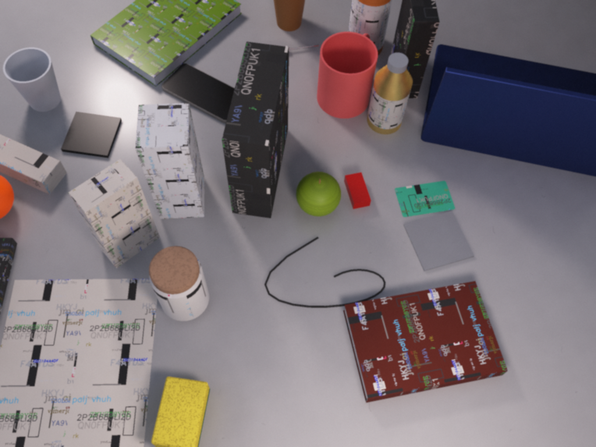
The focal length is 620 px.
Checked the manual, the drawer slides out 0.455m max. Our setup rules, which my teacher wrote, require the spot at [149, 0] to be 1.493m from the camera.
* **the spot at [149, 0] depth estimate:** 1.154m
